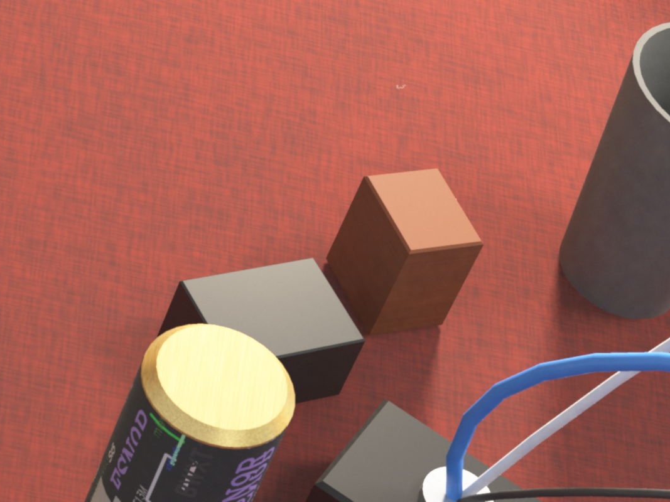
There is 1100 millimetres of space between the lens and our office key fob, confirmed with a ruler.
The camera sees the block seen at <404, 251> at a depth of 1081 millimetres.
